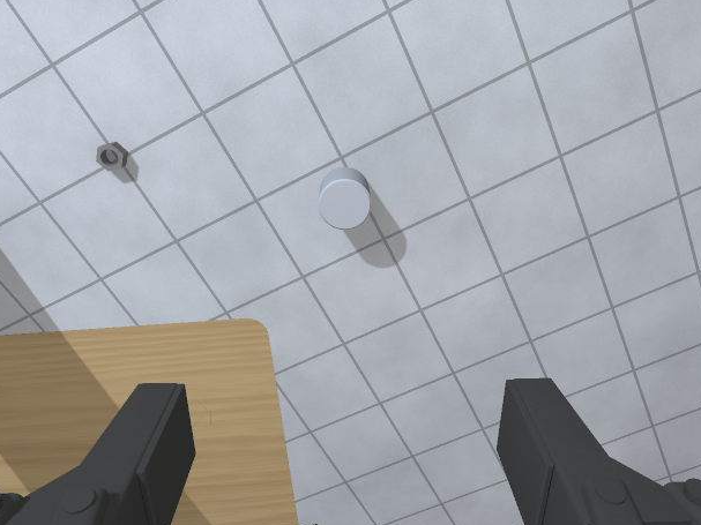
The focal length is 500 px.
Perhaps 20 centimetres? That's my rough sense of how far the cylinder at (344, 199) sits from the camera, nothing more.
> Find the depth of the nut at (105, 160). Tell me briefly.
The distance between the lens and the nut at (105, 160) is 26.2 centimetres.
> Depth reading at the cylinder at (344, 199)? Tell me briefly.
The distance from the camera to the cylinder at (344, 199) is 24.9 centimetres.
